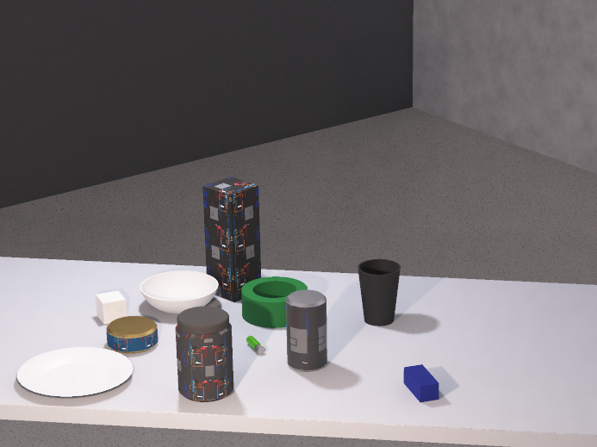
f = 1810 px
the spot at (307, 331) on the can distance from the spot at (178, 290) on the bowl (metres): 0.4
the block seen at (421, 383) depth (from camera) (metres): 2.88
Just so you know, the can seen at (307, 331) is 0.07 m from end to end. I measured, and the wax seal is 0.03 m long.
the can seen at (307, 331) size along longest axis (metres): 0.07
